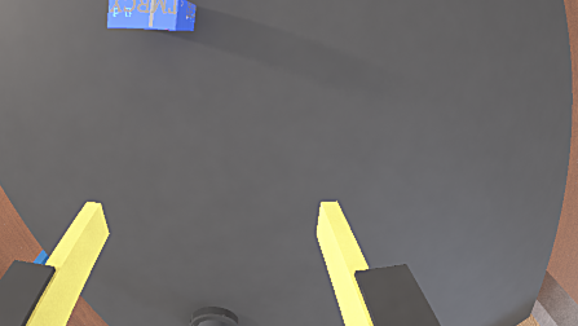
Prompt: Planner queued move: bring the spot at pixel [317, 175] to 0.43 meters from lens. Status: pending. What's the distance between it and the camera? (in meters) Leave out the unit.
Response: 0.42

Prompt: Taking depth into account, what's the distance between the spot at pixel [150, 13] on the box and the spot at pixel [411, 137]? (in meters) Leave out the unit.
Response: 0.36

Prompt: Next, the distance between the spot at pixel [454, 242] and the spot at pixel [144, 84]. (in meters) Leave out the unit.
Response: 0.56

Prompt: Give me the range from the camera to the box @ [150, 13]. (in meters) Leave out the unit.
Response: 0.23

